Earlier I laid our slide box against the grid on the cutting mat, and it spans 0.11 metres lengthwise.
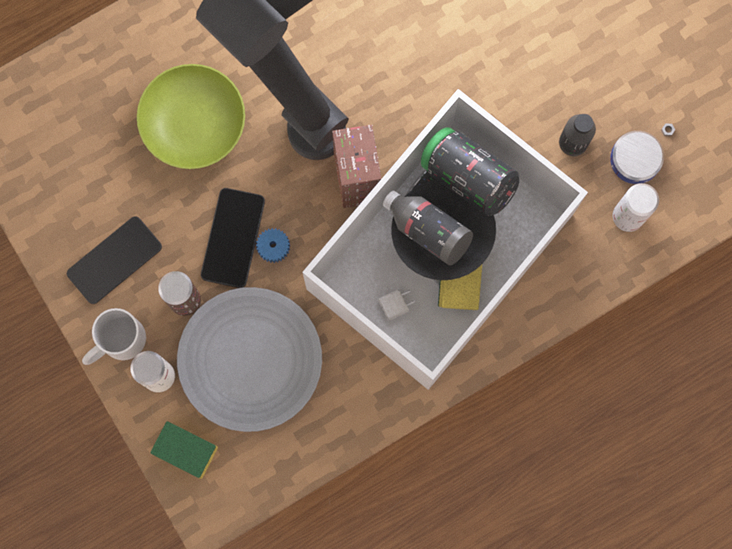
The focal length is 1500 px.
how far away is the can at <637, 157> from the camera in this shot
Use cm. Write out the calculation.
True size ≈ 9.0 cm
Endpoints: (618, 176), (656, 138)
Size in pixels = sqrt((656 - 618)^2 + (176 - 138)^2) = 54 px
Distance from the camera = focal length * true size / size in pixels = 1500 * 9.0 / 54 = 250.0 cm
